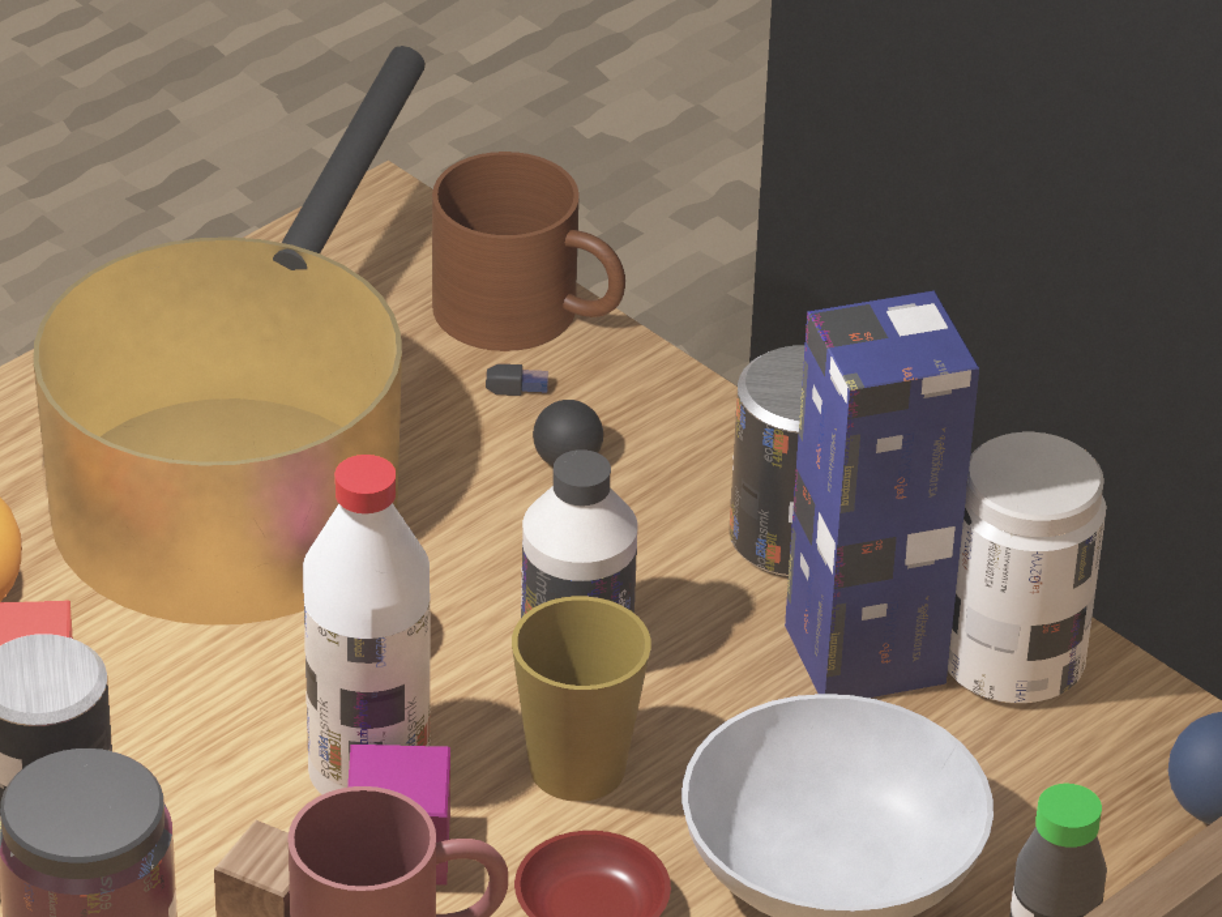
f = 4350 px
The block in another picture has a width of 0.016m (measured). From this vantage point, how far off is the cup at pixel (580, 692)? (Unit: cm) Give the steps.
Actual size ≈ 6.2 cm
Edges: (517, 685), (636, 710)
Size in the image = sqrt((636 - 517)^2 + (710 - 685)^2) = 122 px
Depth = focal length * actual size / size in the image = 4350 * 6.2 / 122 = 221.1 cm
